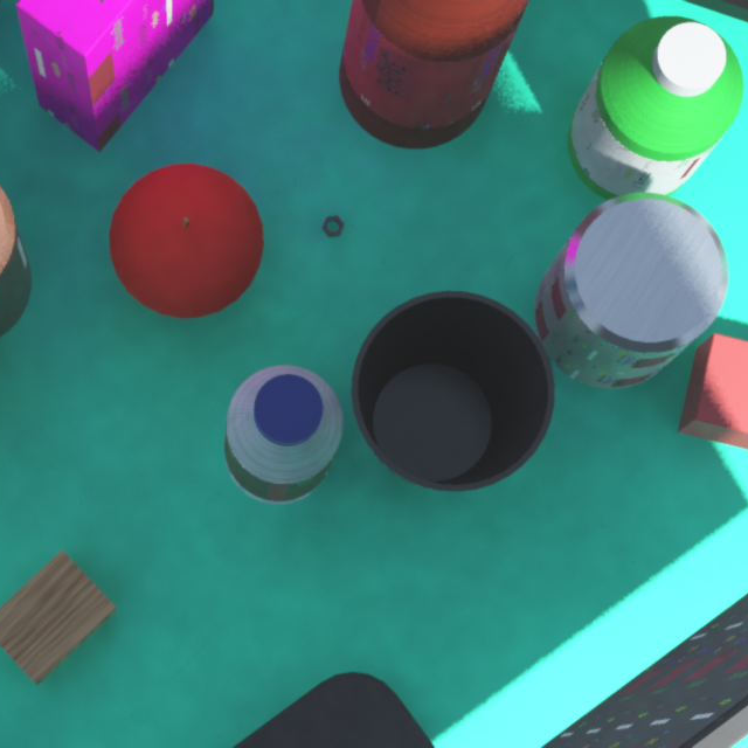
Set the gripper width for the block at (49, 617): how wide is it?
My estimate is 51 mm.
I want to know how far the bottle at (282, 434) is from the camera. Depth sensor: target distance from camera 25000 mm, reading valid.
About 1064 mm, going by the photo. Is 25000 mm a typo?
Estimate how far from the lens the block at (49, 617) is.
Somewhere near 1168 mm.
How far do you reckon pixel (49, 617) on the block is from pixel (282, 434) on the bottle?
About 174 mm.
